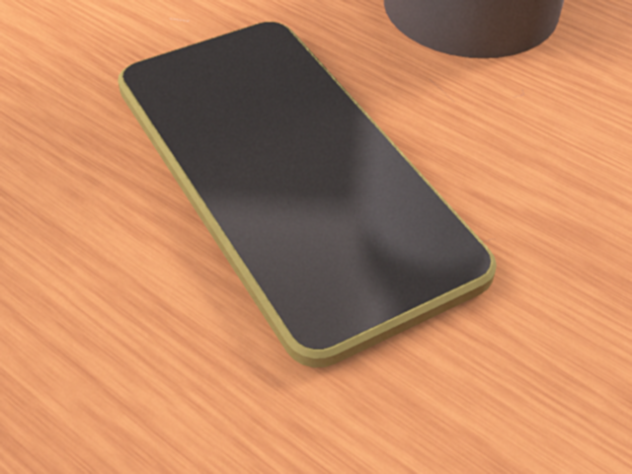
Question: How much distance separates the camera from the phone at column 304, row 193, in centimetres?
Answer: Roughly 29.8 centimeters.

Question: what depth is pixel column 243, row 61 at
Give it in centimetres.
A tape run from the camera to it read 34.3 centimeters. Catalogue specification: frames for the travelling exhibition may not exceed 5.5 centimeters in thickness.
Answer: That's 34.3 centimeters.

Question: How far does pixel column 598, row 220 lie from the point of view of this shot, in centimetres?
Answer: That's 30.3 centimeters.

